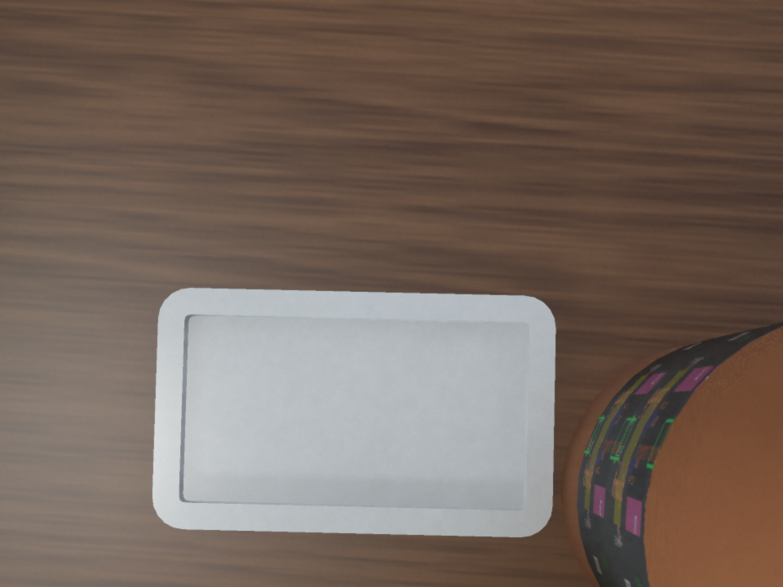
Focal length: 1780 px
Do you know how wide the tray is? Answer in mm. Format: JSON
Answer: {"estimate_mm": 59}
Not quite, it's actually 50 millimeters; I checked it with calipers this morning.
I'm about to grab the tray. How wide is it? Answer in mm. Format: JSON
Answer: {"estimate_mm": 50}
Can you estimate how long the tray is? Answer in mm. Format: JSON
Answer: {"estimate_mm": 83}
